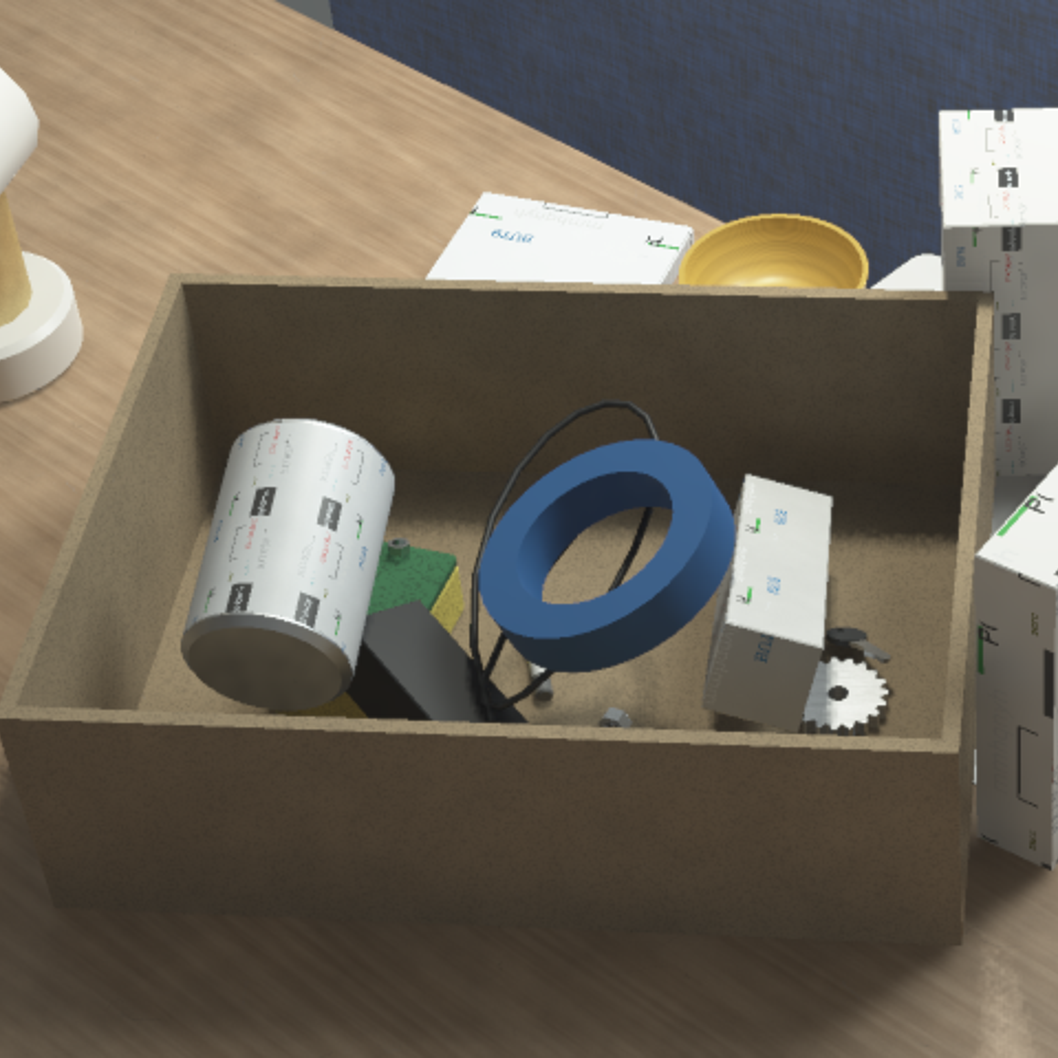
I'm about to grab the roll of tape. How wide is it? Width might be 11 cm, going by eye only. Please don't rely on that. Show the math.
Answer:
Distance from the camera ≈ 133.0 cm
Edge pixels: (500, 627), (713, 485)
Apparent size = √((713 - 500)² + (627 - 485)²) = 256 px
Focal length ≈ 3070 px
True size = distance from the camera × apparent size / focal length = 133.0 × 256 / 3070 = 11.1 cm
